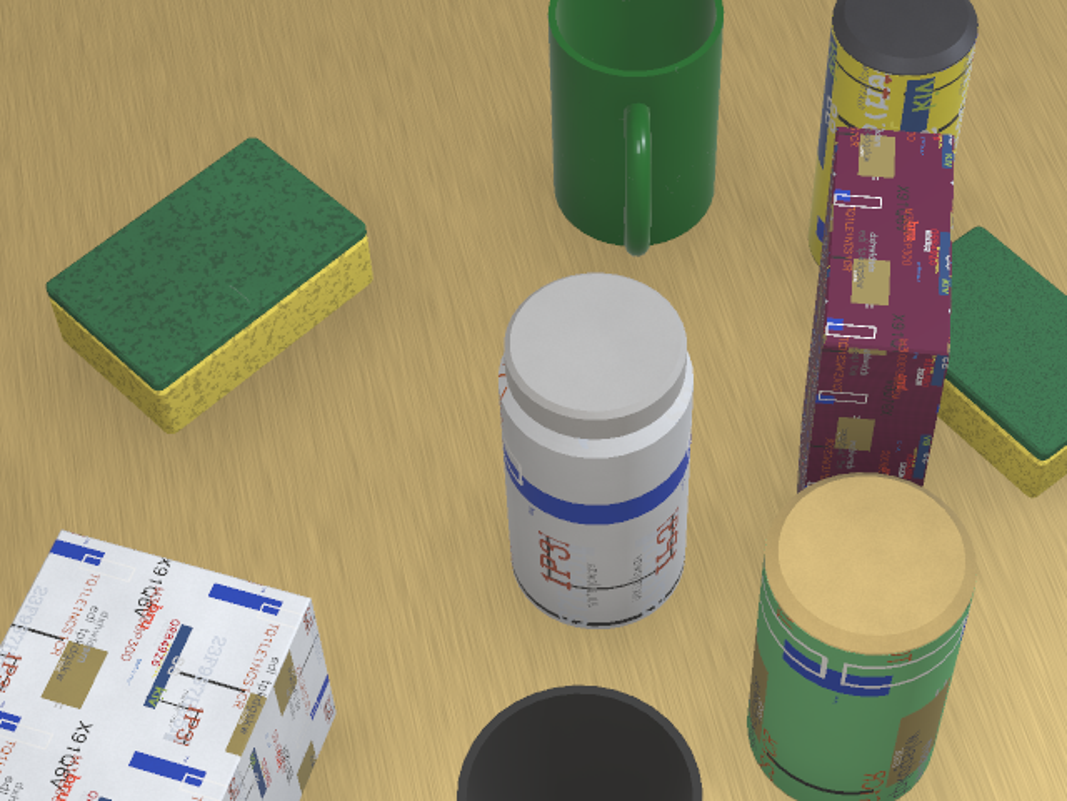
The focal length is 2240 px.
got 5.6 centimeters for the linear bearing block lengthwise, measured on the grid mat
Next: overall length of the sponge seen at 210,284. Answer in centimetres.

11.6

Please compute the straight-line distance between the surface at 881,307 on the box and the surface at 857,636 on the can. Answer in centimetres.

10.1

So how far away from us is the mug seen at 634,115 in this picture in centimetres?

85.1

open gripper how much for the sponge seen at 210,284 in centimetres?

7.8

